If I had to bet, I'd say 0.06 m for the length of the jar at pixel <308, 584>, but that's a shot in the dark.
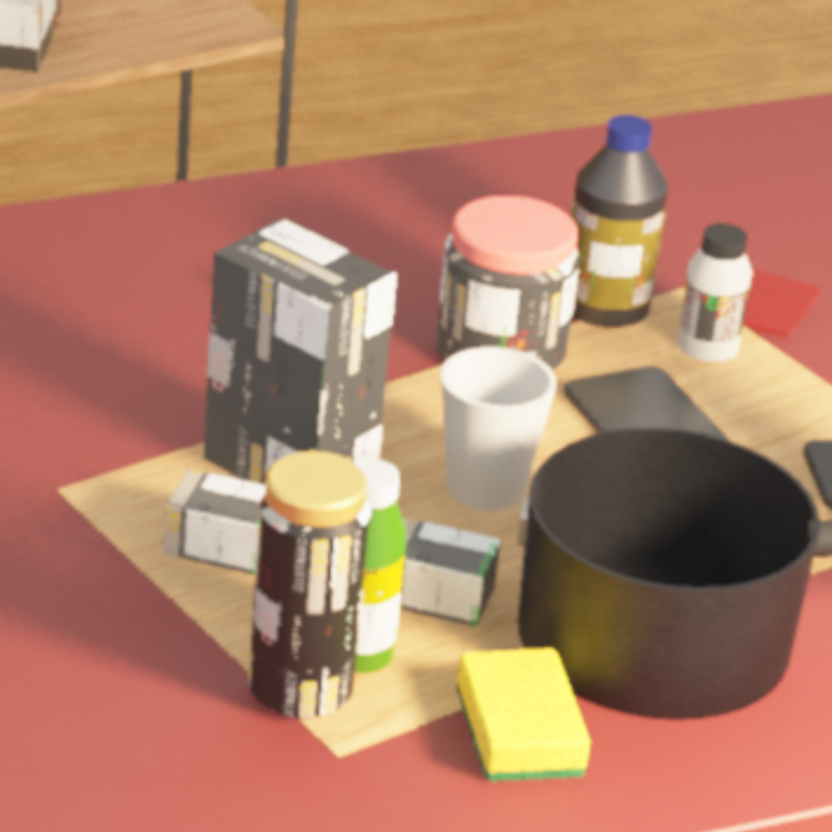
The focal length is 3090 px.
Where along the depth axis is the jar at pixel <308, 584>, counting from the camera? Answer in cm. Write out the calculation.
Real span ~ 15.5 cm
Endpoints: (296, 715), (320, 454)
Span in pixels = sqrt((320 - 296)**2 + (715 - 454)**2) = 262 px
Distance = focal length * real span / span in pixels = 3090 * 15.5 / 262 = 182.8 cm
